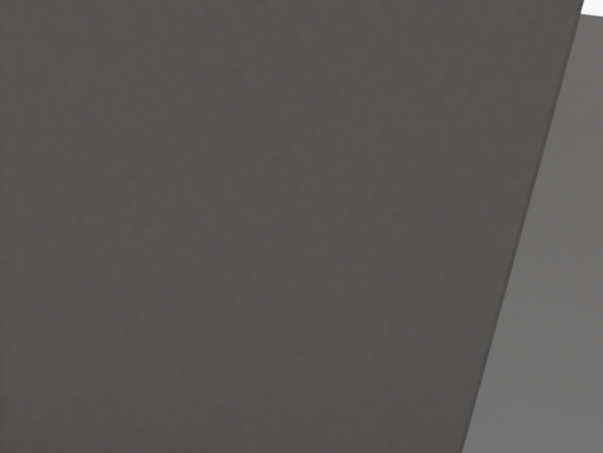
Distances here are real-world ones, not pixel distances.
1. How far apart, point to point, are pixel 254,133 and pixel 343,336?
~9 cm.
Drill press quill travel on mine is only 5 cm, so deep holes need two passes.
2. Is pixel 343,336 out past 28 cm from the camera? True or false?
True.
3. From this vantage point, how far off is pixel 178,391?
~37 cm.
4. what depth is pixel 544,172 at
~328 cm.
